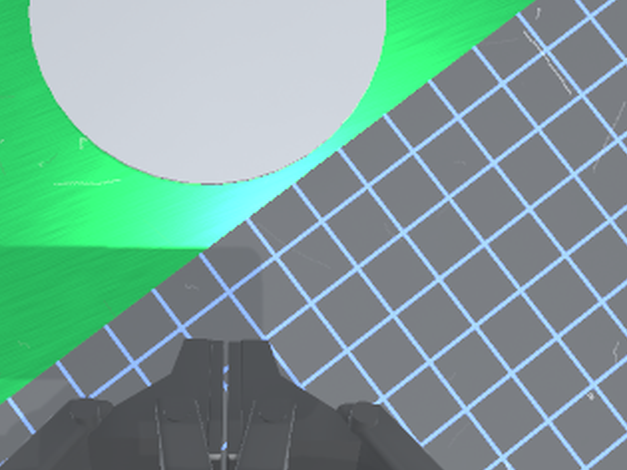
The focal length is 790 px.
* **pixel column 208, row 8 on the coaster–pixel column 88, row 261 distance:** 0.077 metres
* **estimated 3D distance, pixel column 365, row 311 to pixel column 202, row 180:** 0.057 metres
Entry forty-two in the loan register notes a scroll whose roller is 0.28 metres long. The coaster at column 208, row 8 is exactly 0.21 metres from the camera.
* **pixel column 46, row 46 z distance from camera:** 0.205 metres
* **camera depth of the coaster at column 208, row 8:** 0.21 metres
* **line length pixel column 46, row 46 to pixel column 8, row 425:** 0.101 metres
